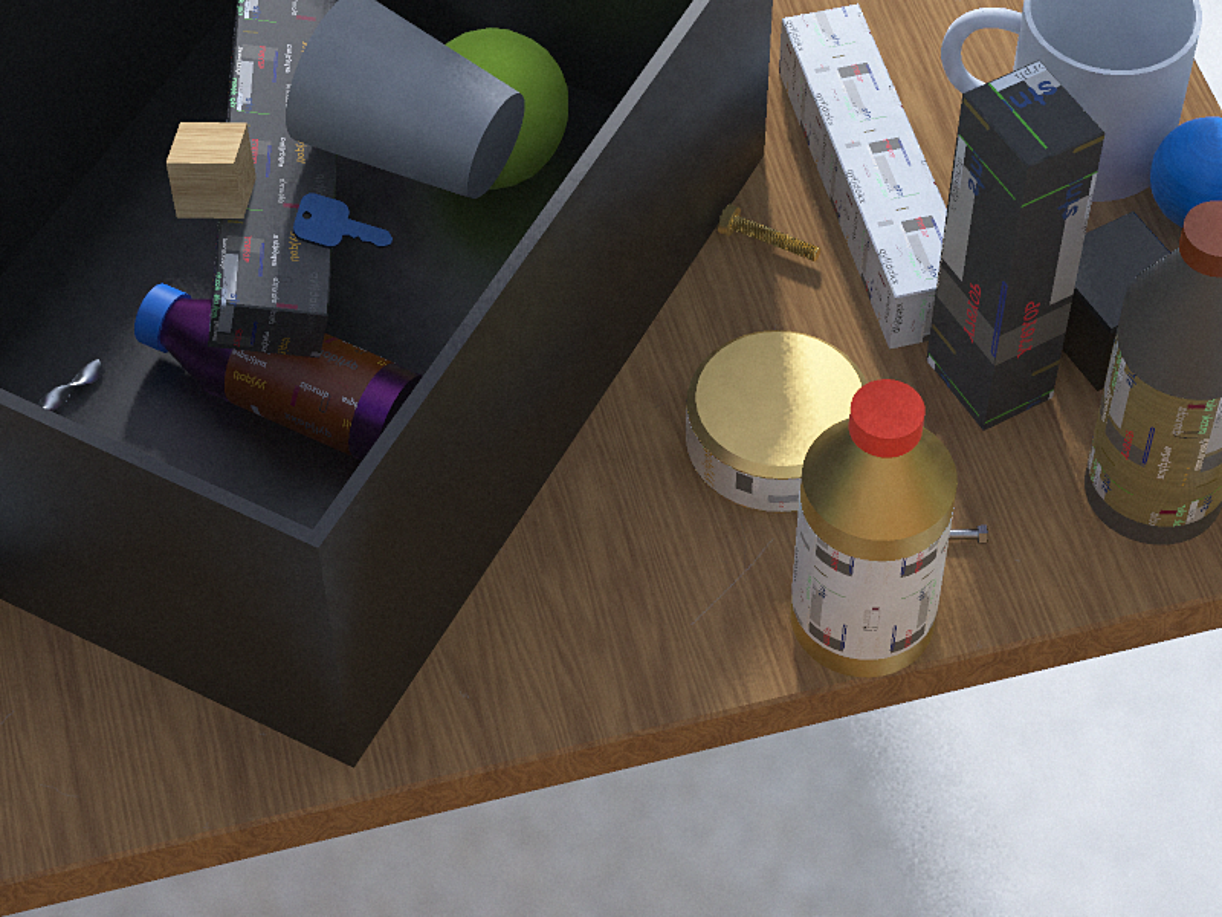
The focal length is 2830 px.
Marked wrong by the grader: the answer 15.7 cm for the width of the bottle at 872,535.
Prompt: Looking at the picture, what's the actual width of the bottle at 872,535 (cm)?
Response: Looks like 6.3 cm.

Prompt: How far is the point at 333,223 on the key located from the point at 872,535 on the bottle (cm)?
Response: roughly 29.5 cm

